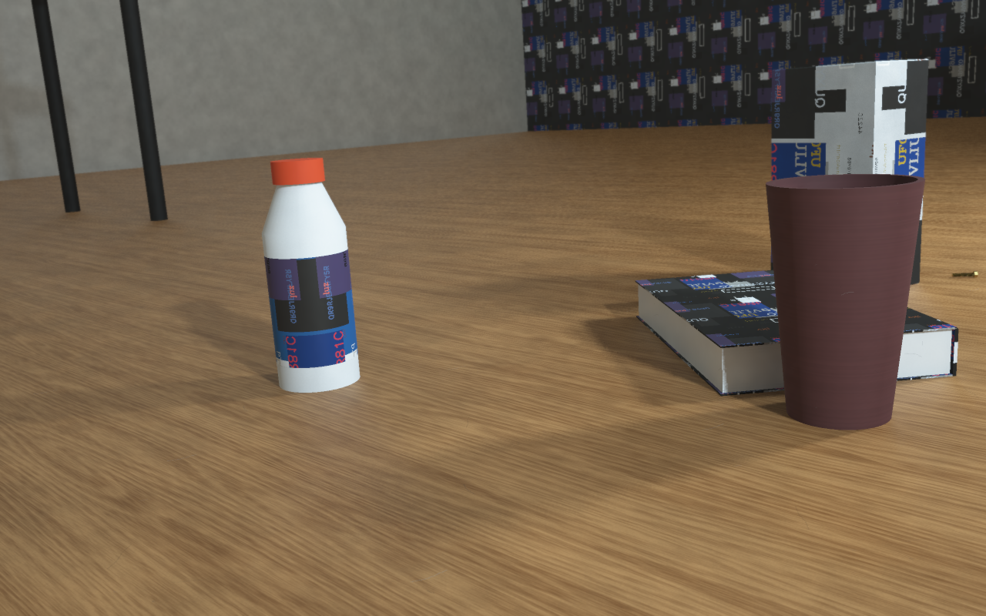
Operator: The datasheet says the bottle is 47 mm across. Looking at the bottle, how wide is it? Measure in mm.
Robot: 47 mm
